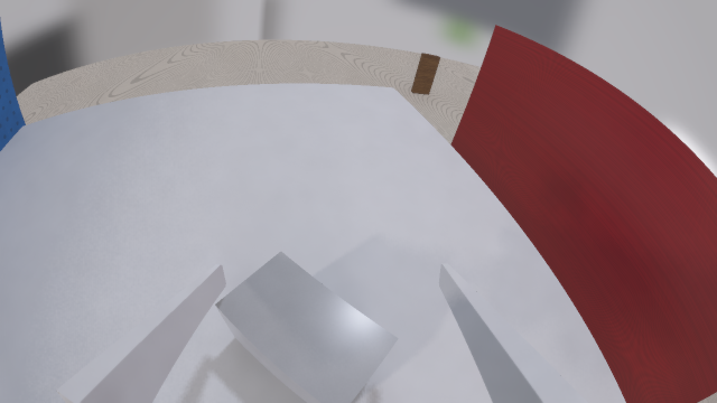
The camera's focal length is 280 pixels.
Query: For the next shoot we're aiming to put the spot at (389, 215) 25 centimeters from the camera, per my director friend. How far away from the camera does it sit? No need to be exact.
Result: About 28 centimeters
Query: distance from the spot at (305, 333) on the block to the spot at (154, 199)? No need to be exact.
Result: About 22 centimeters
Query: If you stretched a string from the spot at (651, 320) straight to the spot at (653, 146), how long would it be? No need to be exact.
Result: About 29 centimeters
